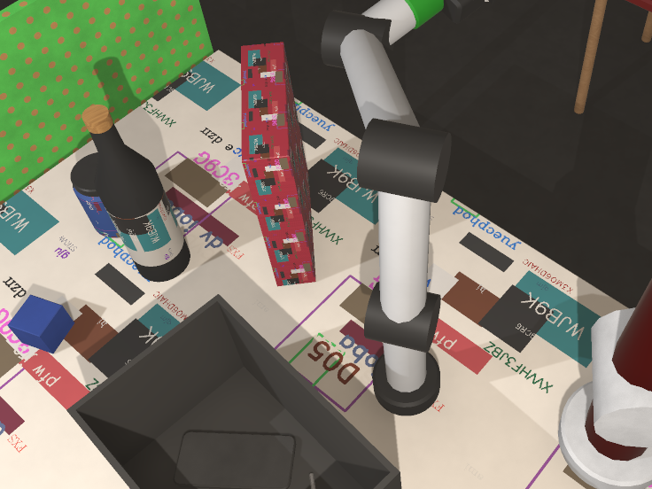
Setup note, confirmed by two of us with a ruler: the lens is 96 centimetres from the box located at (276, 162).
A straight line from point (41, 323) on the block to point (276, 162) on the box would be 40 centimetres long.
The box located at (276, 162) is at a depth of 96 centimetres.
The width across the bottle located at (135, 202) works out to 7 centimetres.
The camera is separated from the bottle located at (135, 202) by 103 centimetres.
